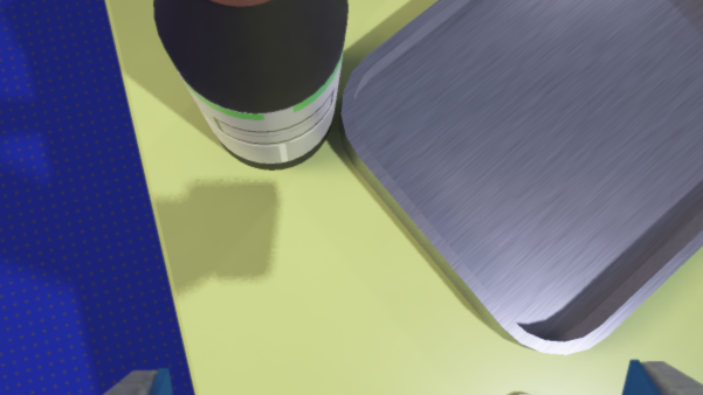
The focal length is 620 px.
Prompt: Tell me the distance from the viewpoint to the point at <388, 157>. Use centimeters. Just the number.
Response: 26.2

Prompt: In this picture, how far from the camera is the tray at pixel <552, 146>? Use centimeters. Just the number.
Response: 26.8

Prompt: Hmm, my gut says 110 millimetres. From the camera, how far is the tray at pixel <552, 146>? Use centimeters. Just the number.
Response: 26.8

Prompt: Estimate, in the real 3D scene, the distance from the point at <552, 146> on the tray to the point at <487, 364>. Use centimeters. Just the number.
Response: 9.7

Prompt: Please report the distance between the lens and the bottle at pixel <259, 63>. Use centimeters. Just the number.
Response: 15.2

